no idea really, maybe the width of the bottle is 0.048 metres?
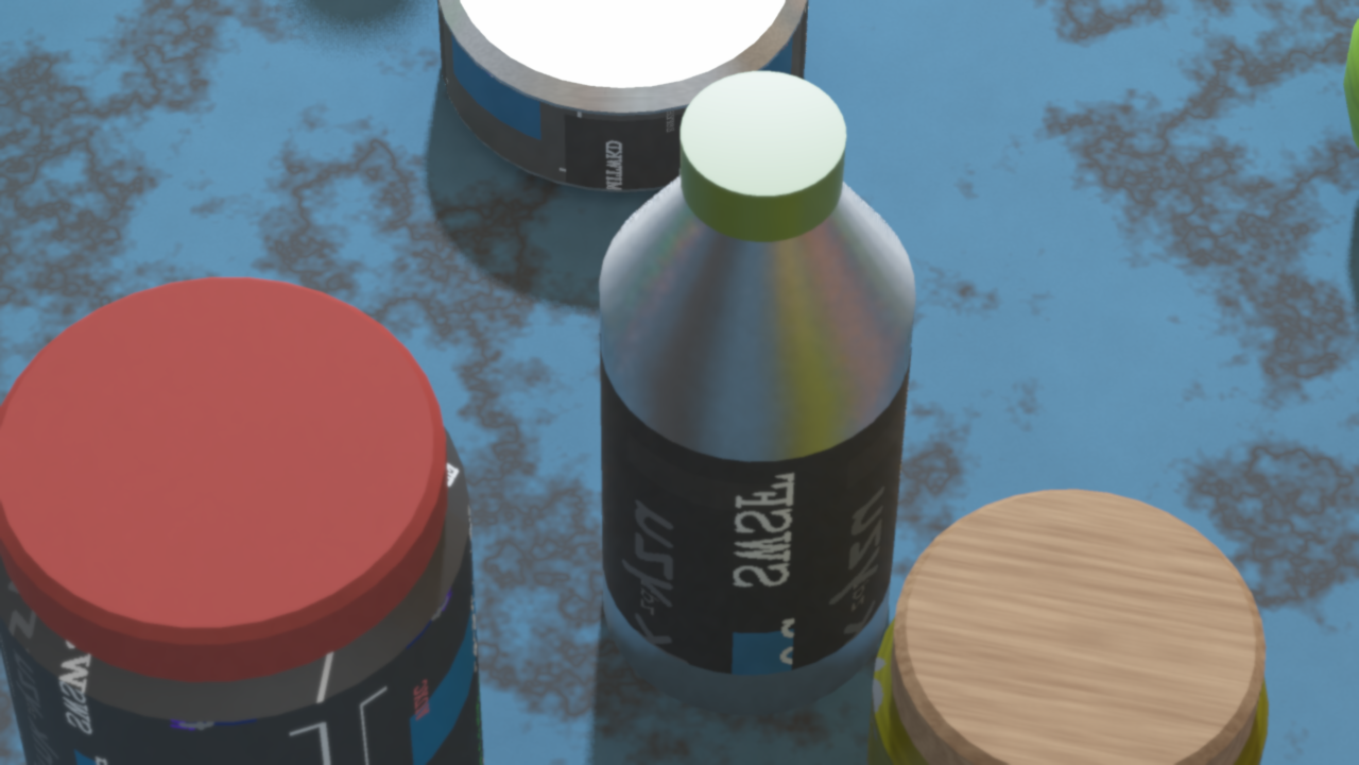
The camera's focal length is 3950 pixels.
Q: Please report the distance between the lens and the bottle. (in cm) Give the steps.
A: Actual size ≈ 5.9 cm
Endpoints: (600, 393), (907, 393)
Apparent size = 907 - 600 = 307 px
Depth = focal length × actual size / apparent size = 3950 × 5.9 / 307 = 75.9 cm
